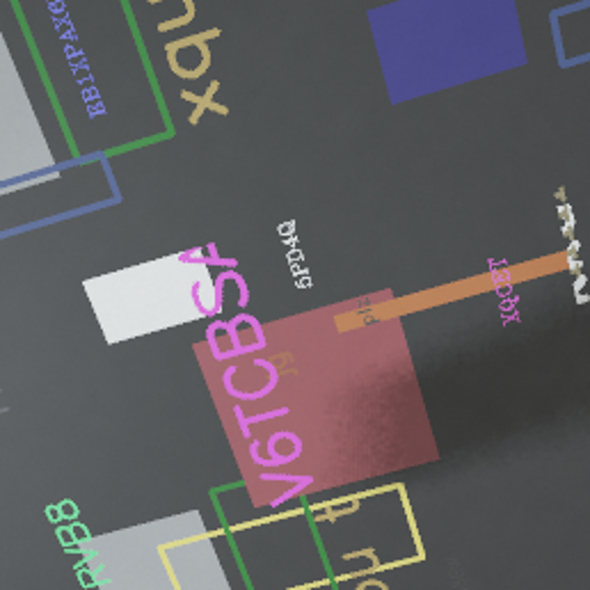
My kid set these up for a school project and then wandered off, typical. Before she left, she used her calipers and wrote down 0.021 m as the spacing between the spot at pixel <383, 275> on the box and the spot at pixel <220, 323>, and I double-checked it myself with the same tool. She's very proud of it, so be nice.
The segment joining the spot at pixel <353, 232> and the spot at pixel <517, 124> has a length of 0.023 m.
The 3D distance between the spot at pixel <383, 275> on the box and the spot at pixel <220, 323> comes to 0.021 m.
